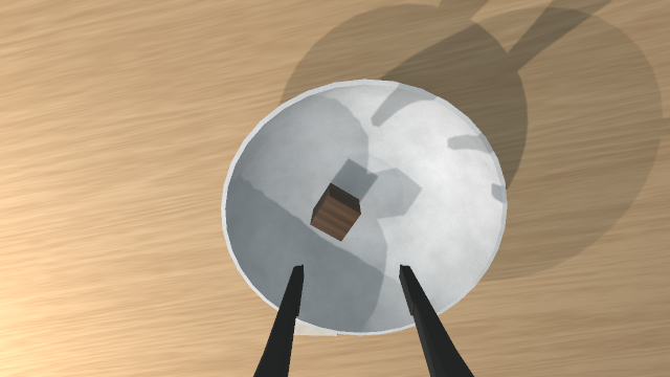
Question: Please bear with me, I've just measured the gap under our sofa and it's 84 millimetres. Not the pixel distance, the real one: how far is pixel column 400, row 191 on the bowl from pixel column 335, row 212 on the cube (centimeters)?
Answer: about 6.4 cm

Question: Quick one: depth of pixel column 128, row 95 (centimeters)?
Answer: about 24 cm

